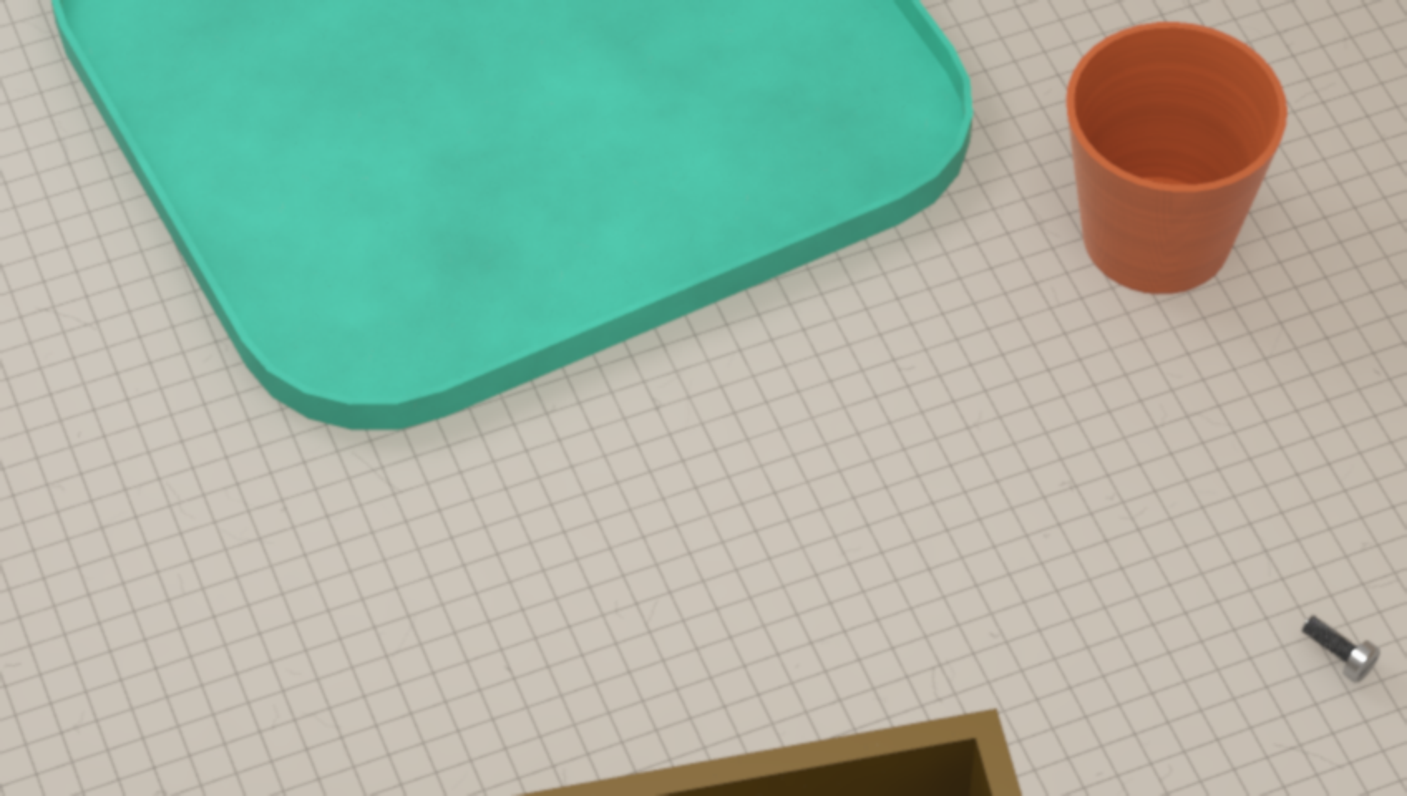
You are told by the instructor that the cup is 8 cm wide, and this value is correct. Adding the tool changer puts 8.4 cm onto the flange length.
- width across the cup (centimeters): 8
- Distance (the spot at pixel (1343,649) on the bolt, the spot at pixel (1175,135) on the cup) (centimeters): 24
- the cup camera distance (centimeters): 162
